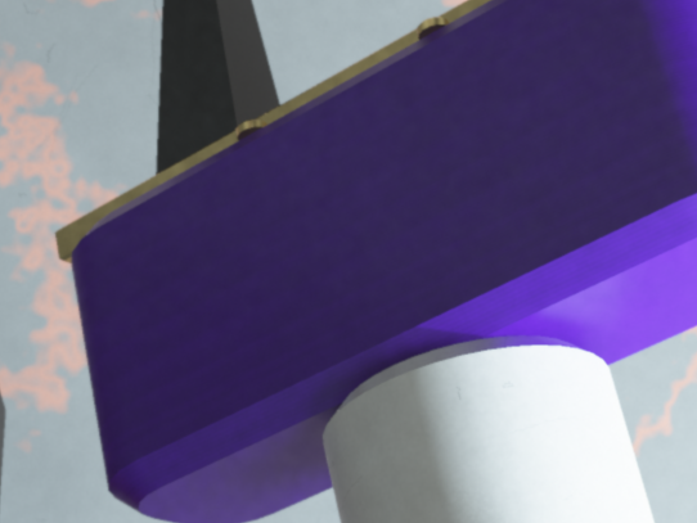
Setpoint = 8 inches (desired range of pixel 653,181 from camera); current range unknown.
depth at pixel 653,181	9 inches
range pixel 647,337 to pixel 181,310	3 inches
